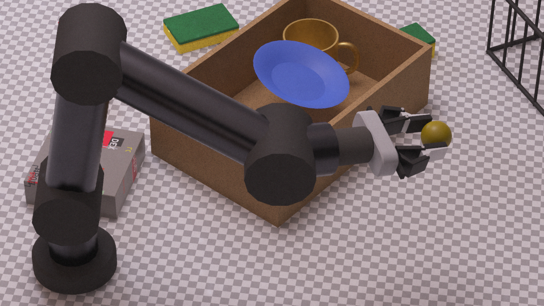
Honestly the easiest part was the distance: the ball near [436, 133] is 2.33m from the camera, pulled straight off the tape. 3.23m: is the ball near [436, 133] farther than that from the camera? no
